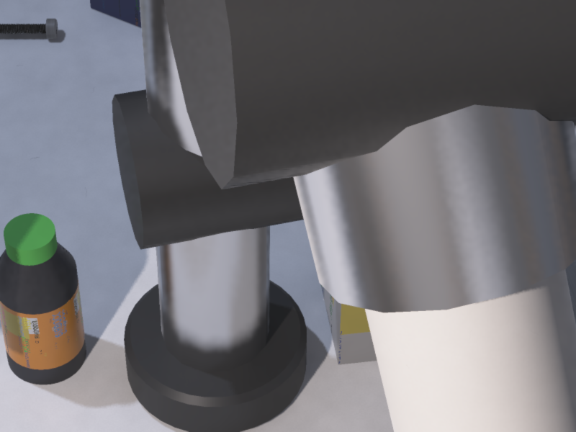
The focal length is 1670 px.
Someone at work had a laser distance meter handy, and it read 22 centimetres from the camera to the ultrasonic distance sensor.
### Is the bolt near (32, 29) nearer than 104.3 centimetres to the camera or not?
no

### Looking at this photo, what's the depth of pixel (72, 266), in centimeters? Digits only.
99.6

